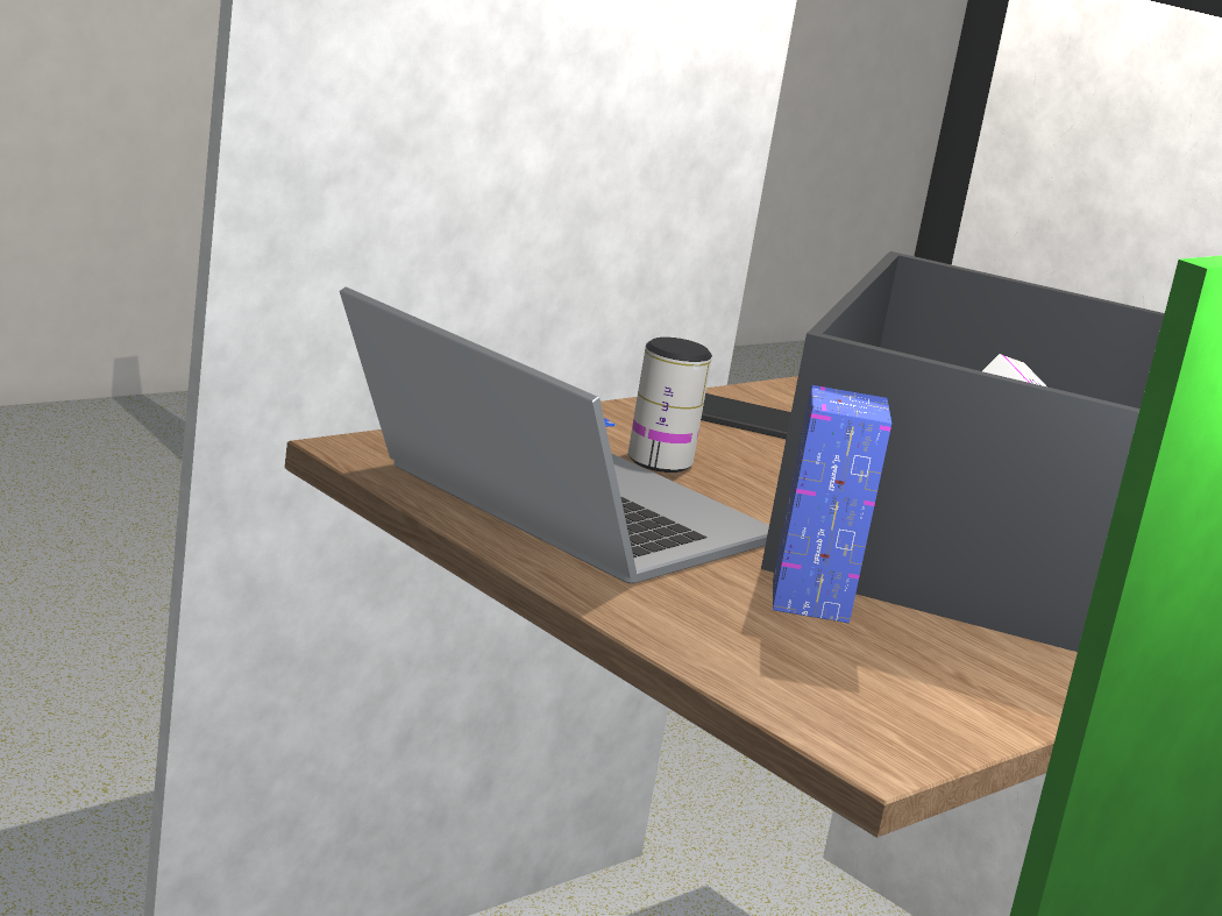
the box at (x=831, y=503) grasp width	0.07 m
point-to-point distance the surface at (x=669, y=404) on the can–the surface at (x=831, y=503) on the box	0.33 m
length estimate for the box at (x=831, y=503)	0.19 m
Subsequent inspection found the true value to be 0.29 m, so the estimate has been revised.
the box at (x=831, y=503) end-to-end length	0.29 m
